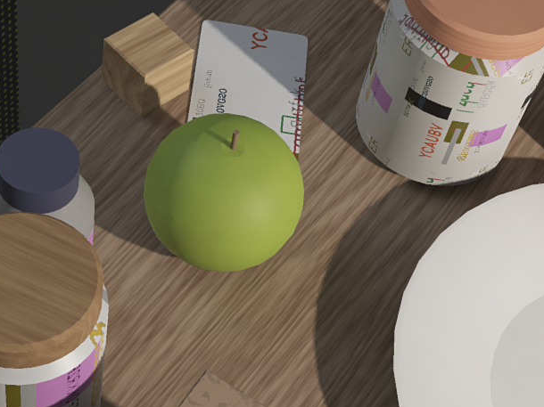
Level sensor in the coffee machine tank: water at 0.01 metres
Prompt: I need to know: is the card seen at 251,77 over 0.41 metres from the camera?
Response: yep

